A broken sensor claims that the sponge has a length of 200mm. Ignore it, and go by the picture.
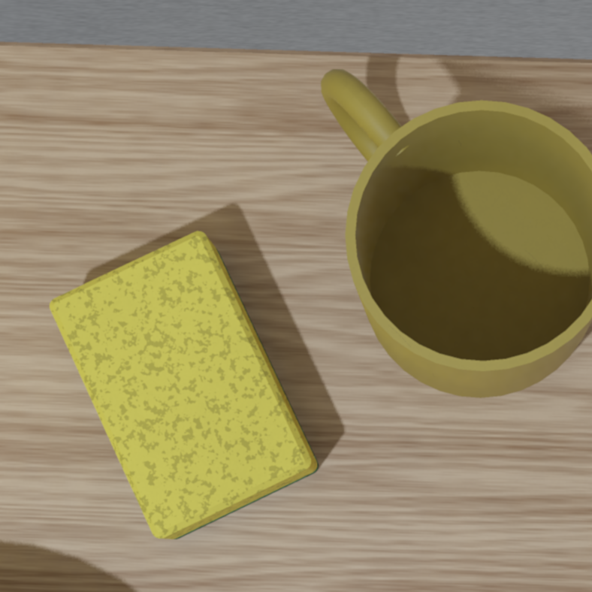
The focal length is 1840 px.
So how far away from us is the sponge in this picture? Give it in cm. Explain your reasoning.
Real span ≈ 8.9 cm
Endpoints: (125, 265), (240, 508)
Span in pixels = √((240 - 125)² + (508 - 265)²) = 269 px
Distance = focal length × real span / span in pixels = 1840 × 8.9 / 269 = 60.9 cm
